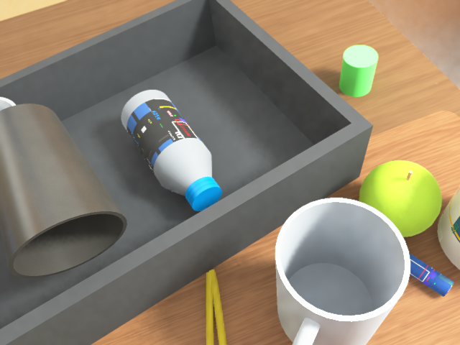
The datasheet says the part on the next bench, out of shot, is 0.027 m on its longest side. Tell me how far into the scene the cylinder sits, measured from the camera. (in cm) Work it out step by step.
Real span ~ 5.3 cm
Edge pixels: (351, 95), (363, 45)
Span in pixels = sqrt((363 - 351)**2 + (95 - 45)**2) = 51 px
Focal length ~ 420 px
Depth = focal length * real span / span in pixels = 420 * 5.3 / 51 = 43.6 cm
